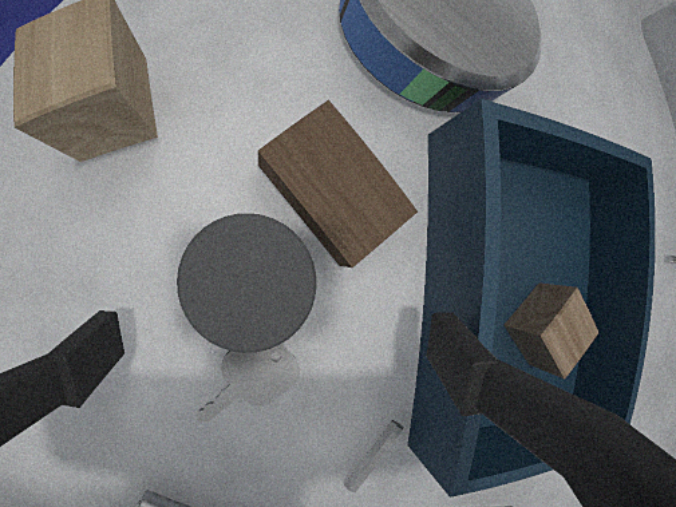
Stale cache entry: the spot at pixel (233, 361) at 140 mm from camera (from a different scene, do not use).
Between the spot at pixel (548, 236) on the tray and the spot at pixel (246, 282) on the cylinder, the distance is 140 mm.
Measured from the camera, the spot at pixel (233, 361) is 131 mm away.
